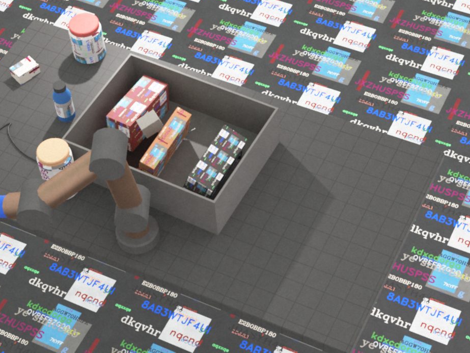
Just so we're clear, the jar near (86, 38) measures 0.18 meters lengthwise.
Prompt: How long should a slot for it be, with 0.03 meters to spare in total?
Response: 0.21 meters

